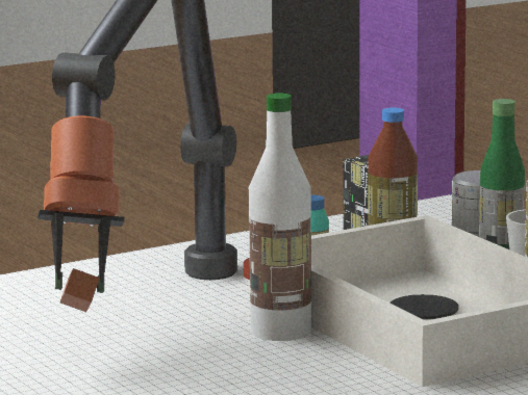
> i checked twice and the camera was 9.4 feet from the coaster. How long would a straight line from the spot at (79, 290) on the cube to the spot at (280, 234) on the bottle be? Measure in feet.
I get 0.9 feet.
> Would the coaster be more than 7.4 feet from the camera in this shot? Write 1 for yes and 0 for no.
1
